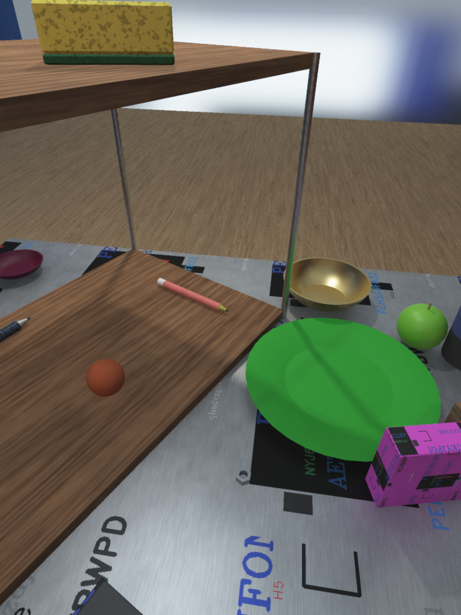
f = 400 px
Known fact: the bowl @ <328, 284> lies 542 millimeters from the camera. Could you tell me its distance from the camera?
The camera is 542 millimeters from the bowl @ <328, 284>.
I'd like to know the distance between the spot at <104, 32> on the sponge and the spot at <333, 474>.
344 millimeters
